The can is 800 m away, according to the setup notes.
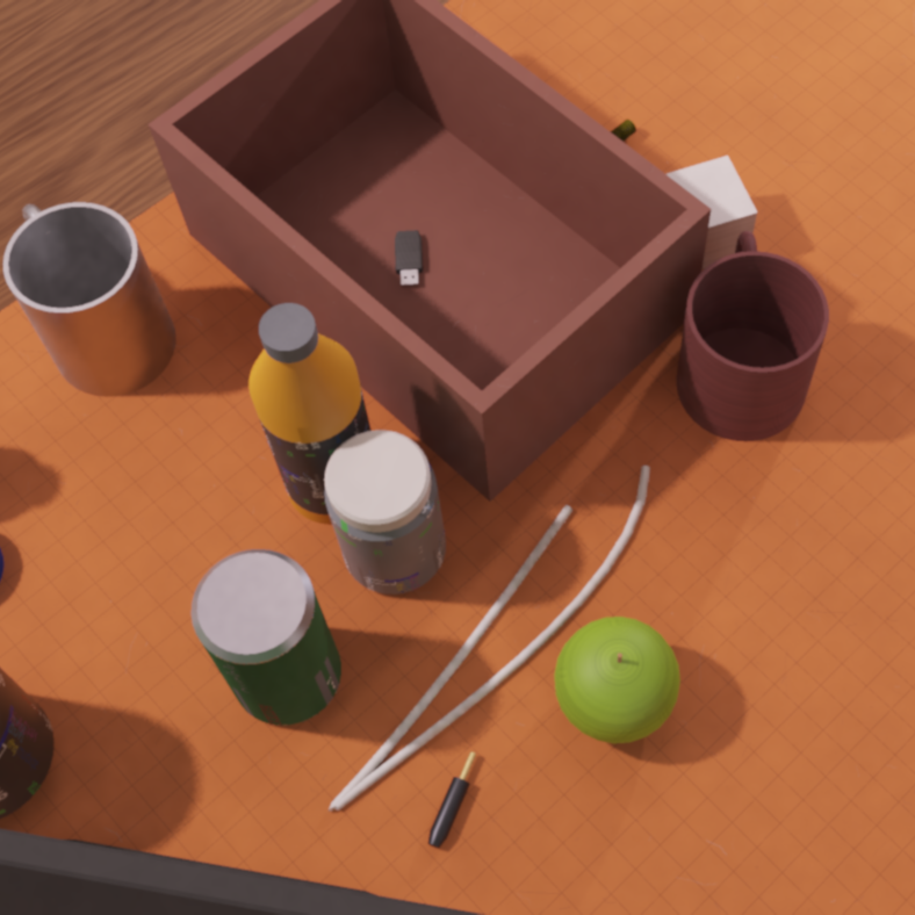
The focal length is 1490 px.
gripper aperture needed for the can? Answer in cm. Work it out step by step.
800 m can't be right, so I'll go by the picture.
Depth ≈ 79.6 cm
Edge pixels: (218, 668), (320, 605)
Apparent size = √((320 - 218)² + (668 - 605)²) = 120 px
Actual size = depth × apparent size / focal length = 79.6 × 120 / 1490 = 6.4 cm
